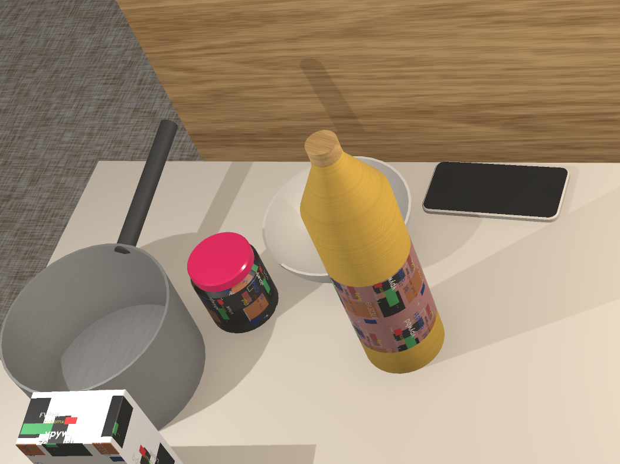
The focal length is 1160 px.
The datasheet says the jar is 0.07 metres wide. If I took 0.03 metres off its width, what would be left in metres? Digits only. 0.04
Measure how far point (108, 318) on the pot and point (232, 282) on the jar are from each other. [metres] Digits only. 0.19
